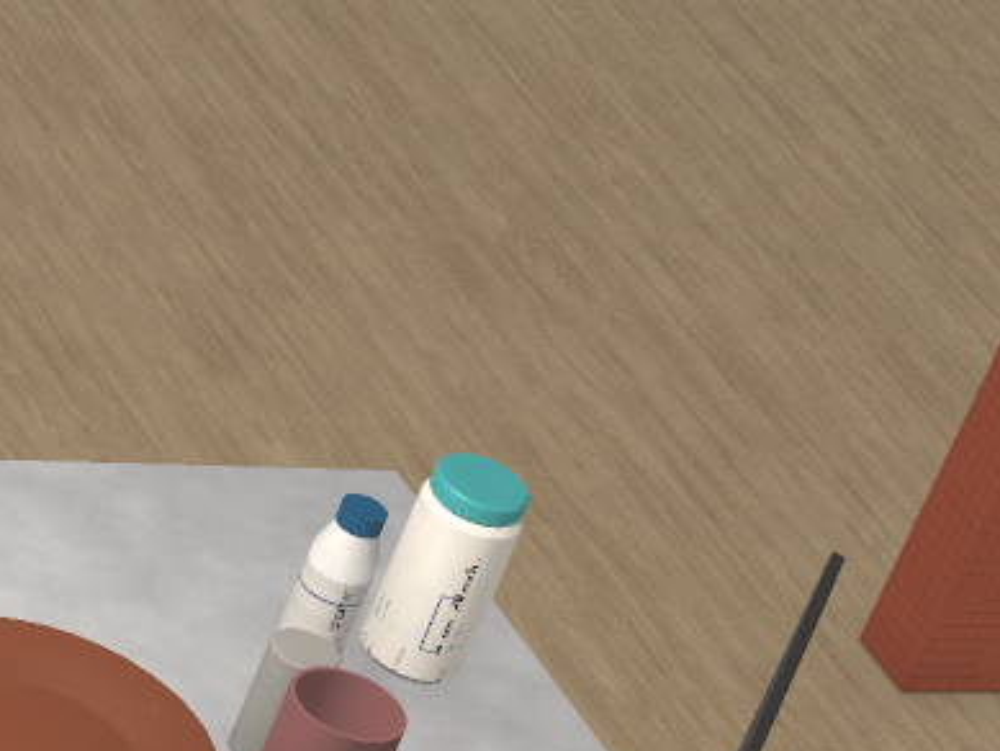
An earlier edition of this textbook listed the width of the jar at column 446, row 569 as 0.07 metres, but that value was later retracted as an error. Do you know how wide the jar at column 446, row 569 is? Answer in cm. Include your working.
Depth ≈ 369.0 cm
Edge pixels: (398, 547), (494, 590)
Apparent size = √((494 − 398)² + (590 − 547)²) = 105 px
Focal length ≈ 5950 px
Physical size = depth × apparent size ÷ focal length = 369.0 × 105 ÷ 5950 = 6.5 cm
